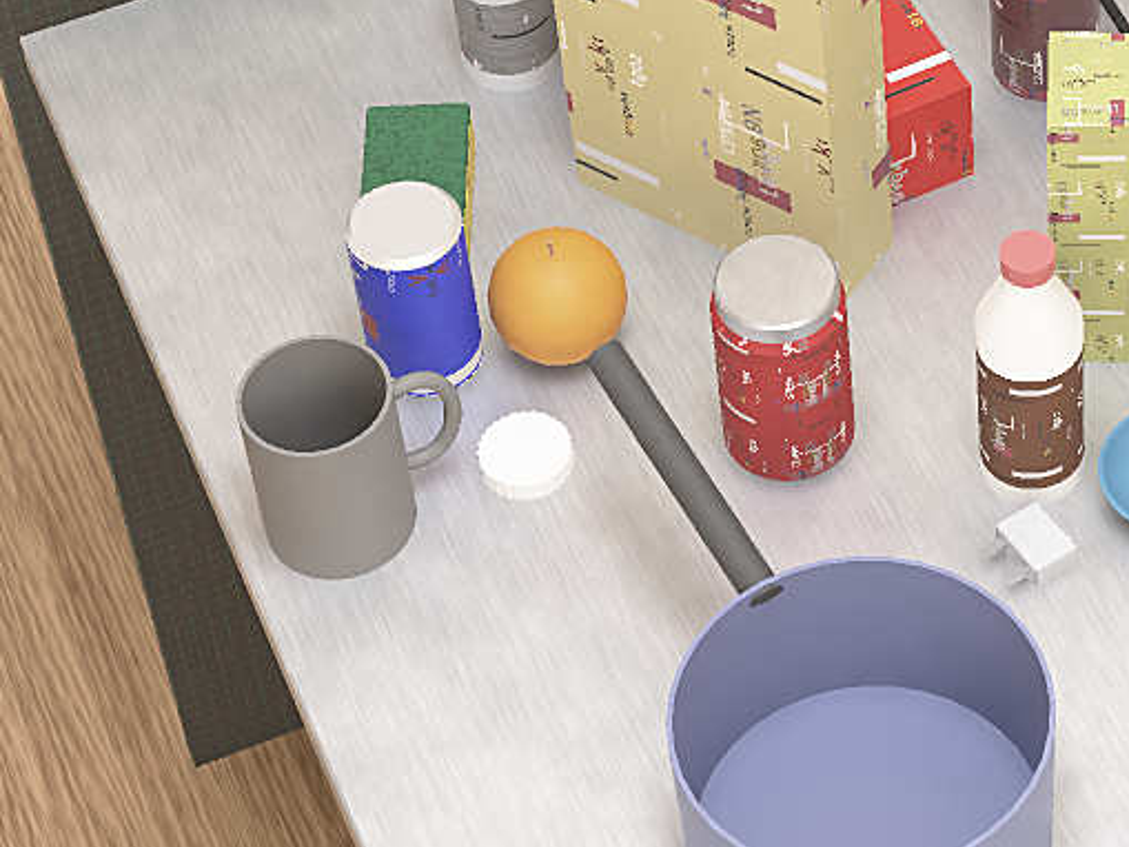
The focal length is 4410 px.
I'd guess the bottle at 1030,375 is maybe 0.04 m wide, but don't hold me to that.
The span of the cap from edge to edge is 0.05 m.
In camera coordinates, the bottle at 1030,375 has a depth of 2.41 m.
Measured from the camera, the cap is 2.5 m away.
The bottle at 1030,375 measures 0.06 m across.
